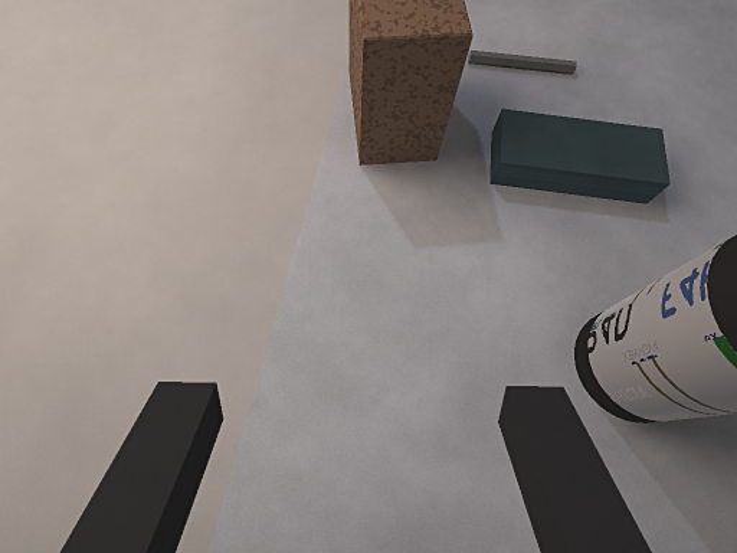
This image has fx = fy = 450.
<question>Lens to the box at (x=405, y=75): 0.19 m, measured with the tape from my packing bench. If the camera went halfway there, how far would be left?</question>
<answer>0.095 m.</answer>
